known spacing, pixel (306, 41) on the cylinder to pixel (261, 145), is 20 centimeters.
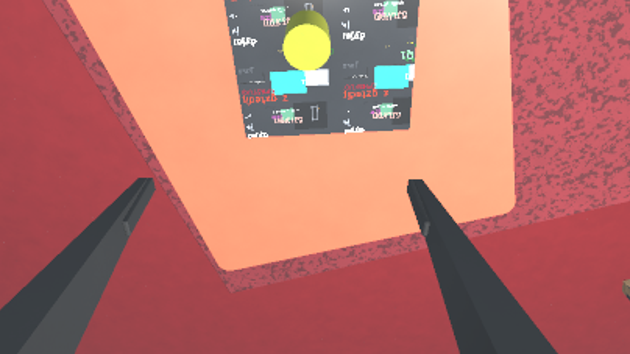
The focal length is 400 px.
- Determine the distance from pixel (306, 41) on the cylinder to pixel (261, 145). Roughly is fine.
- 20 centimeters.
